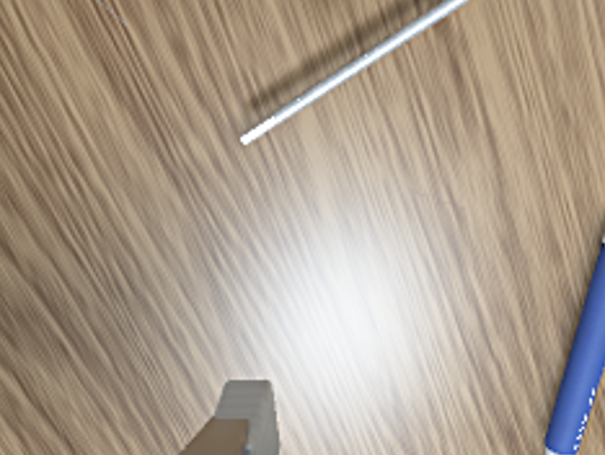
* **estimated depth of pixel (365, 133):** 9 in
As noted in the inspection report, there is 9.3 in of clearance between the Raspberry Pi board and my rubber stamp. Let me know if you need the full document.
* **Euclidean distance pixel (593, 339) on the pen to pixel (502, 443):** 2 in
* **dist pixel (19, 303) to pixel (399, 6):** 5.2 in
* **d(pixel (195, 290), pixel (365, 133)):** 2.6 in
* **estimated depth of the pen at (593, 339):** 9.3 in
